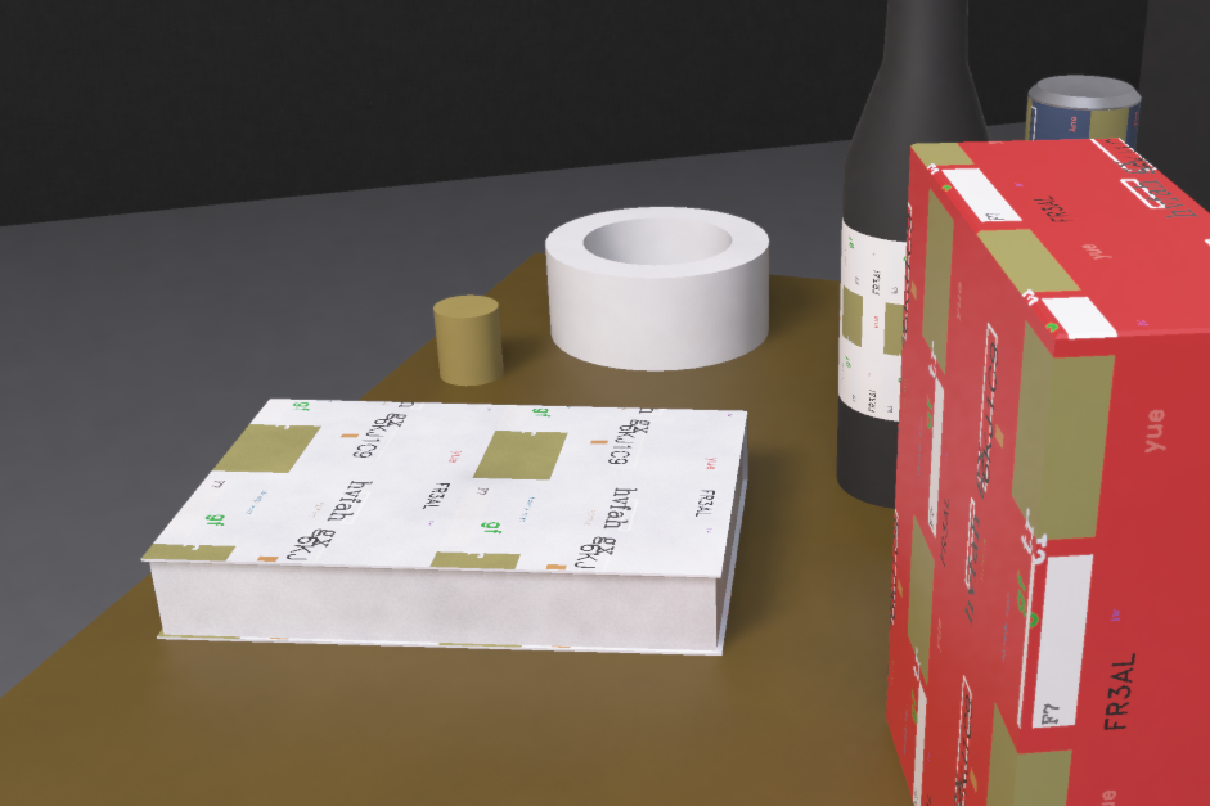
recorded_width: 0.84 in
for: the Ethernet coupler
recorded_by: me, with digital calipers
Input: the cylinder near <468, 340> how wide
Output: 1.2 in.
